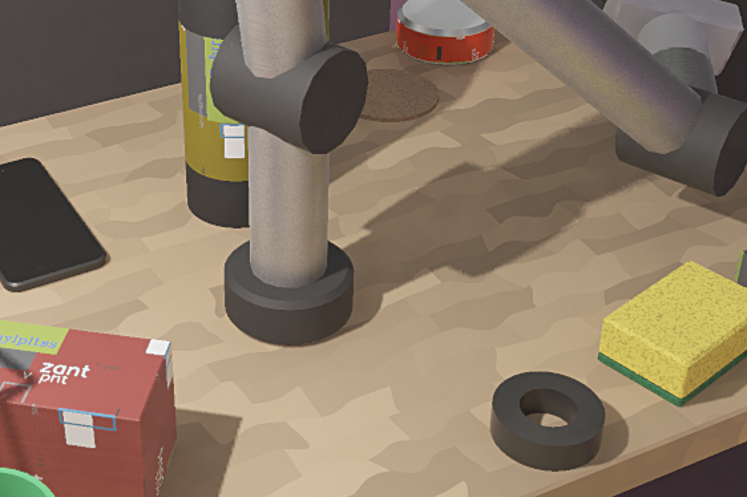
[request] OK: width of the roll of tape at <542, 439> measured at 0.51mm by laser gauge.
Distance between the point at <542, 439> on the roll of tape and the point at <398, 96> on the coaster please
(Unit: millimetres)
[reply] ~422mm
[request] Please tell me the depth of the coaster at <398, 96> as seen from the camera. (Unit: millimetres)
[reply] ~1094mm
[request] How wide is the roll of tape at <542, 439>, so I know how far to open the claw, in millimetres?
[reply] About 61mm, going by the photo. Is 0.51mm a typo?
